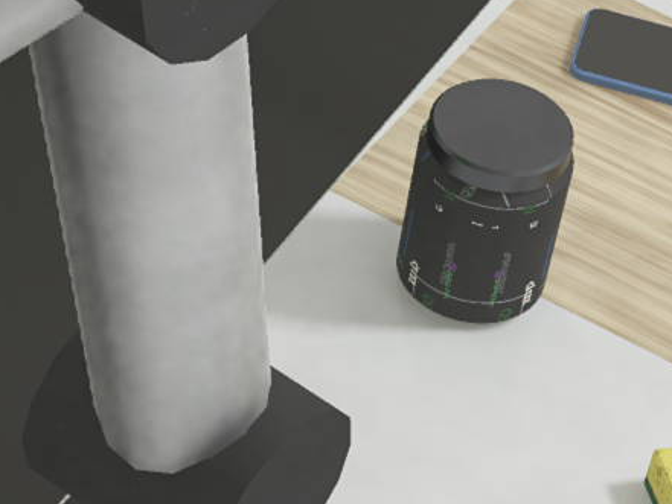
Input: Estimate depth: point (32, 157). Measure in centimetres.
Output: 232.7 cm
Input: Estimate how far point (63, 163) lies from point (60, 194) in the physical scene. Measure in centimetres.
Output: 3.1 cm
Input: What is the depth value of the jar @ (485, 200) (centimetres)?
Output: 129.7 cm
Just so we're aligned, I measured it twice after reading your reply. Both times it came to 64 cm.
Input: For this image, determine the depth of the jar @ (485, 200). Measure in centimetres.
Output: 64 cm
